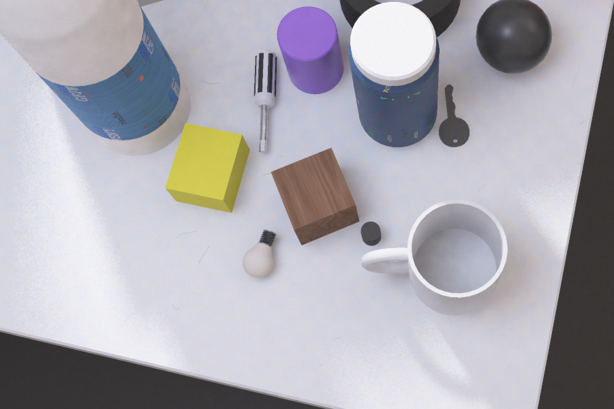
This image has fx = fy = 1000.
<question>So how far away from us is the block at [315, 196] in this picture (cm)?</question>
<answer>It's 78.7 cm away.</answer>
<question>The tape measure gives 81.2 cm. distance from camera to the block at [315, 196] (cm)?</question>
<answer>According to the information above, 81.2 cm.</answer>
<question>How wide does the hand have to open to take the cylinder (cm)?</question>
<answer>4.8 cm wide.</answer>
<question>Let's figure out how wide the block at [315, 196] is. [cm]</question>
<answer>5.3 cm wide.</answer>
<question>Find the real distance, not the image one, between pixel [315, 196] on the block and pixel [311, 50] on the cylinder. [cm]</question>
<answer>12.2 cm</answer>
